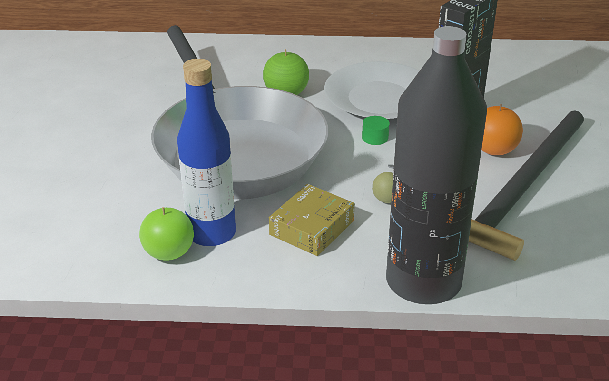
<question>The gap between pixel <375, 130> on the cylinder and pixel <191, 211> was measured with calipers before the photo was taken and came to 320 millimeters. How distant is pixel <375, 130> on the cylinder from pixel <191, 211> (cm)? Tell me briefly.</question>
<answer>Using the given value, 32cm.</answer>
